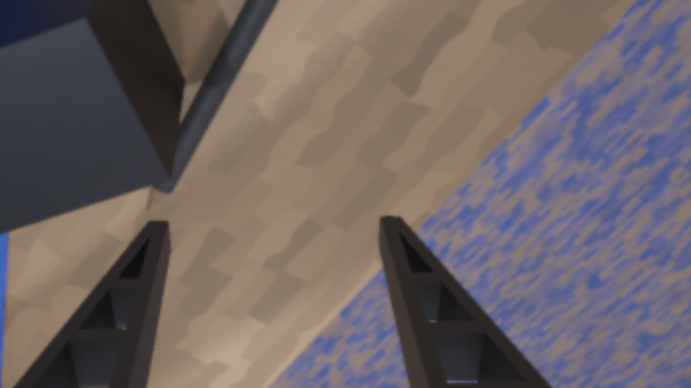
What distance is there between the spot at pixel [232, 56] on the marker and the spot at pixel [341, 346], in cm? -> 132.7
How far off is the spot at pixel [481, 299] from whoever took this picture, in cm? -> 152.8
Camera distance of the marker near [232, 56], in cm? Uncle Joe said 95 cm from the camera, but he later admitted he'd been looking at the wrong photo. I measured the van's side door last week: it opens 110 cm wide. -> 29
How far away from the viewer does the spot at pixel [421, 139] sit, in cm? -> 33.7
